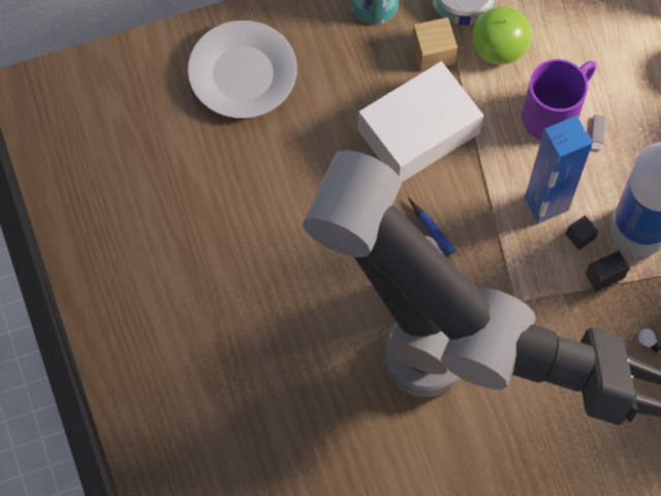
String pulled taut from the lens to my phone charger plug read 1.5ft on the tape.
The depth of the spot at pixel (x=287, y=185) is 8ft.
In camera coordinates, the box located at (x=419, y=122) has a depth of 8ft.
